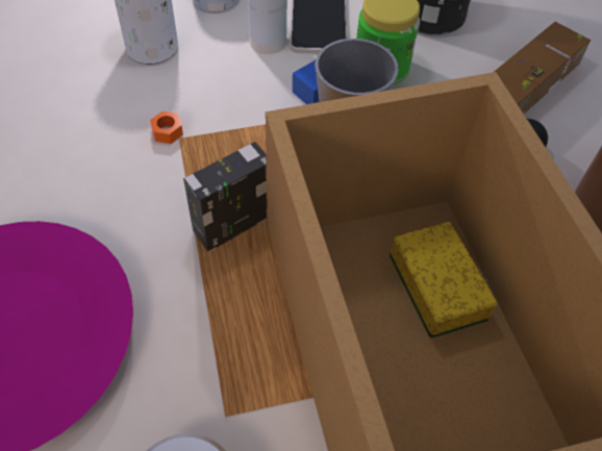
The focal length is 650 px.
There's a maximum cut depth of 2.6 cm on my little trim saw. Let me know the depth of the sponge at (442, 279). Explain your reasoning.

Physical size ≈ 6.4 cm
Edges: (408, 295), (472, 262)
Size in pixels = √((472 - 408)² + (295 - 262)²) = 72 px
Distance from the camera = focal length · physical size / size in pixels = 650 · 6.4 / 72 = 57.8 cm
